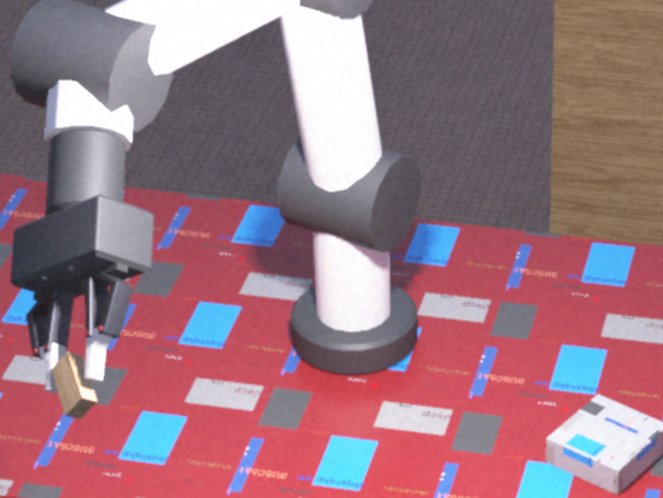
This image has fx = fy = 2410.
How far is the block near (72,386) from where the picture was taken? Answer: 6.2 feet
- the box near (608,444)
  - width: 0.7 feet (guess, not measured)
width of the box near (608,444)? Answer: 0.3 feet
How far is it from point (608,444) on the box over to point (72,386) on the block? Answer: 1.7 feet
